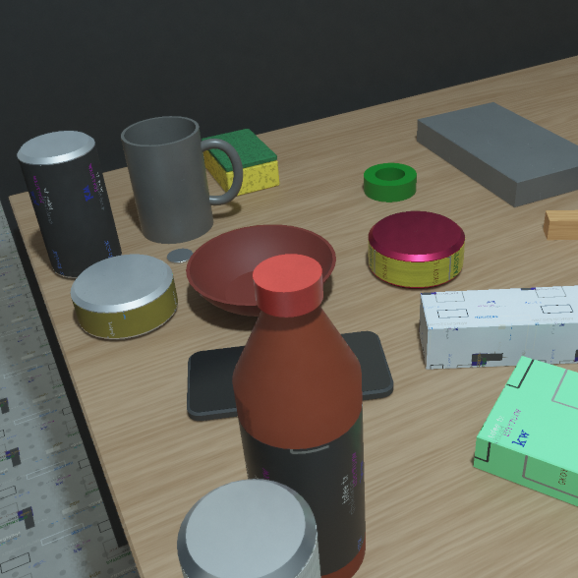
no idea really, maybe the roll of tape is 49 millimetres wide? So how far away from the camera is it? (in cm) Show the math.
Actual size ≈ 5.4 cm
Edges: (364, 182), (416, 182)
Apparent size = 416 - 364 = 52 px
Focal length ≈ 720 px
Depth = focal length × actual size / apparent size = 720 × 5.4 / 52 = 74.8 cm
